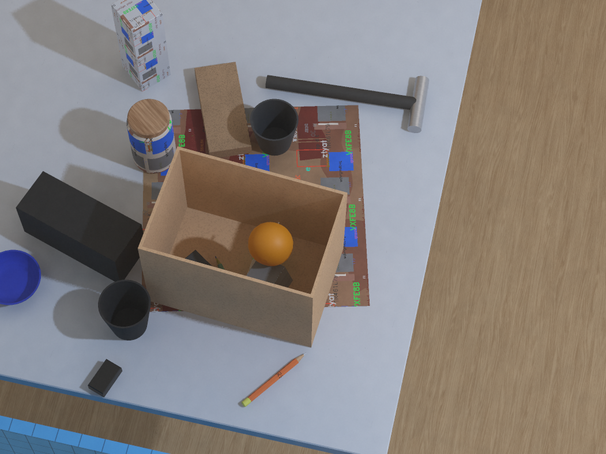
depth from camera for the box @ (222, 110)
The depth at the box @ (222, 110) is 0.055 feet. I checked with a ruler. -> I think there's been a mix-up: it looks like 9.2 feet, not 0.055 feet.
